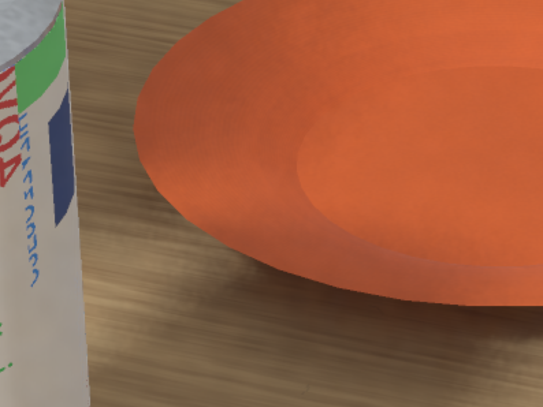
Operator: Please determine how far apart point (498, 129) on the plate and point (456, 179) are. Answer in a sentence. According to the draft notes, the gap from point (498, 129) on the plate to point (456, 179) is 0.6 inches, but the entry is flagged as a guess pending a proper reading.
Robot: As the crow flies, point (498, 129) on the plate to point (456, 179) is 0.9 inches.
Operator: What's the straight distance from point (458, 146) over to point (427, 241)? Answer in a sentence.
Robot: The vector from point (458, 146) to point (427, 241) has a length of 1.4 inches.
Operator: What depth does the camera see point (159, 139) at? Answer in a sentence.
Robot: Along the camera's viewing axis, point (159, 139) is 24.2 inches out.
